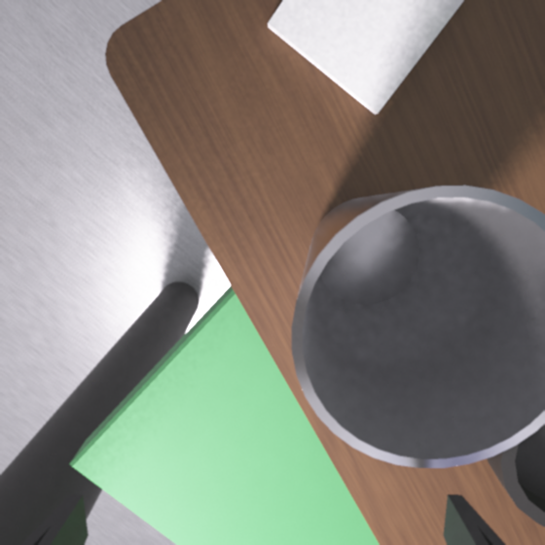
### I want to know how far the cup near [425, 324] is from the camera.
203mm

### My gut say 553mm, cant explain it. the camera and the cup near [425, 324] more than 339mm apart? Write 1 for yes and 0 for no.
0

